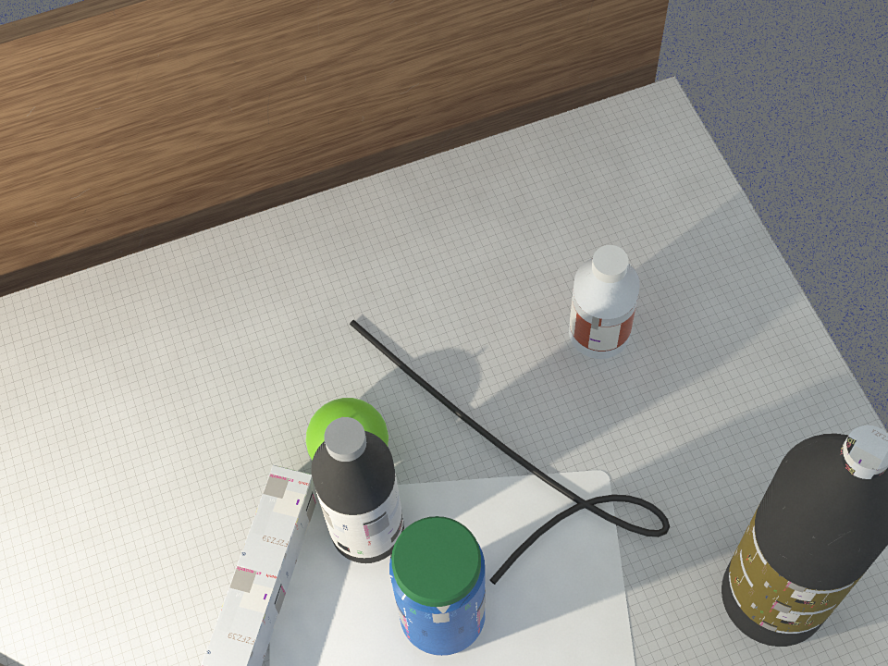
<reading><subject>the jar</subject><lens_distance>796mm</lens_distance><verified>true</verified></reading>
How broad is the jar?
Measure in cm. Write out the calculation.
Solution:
Distance from the camera ≈ 79.6 cm (from the question)
Edges: (392, 585), (485, 585)
Apparent size = 485 − 392 = 93 px
Focal length ≈ 1290 px
True size = distance from the camera × apparent size ÷ focal length = 79.6 × 93 ÷ 1290 = 5.7 cm
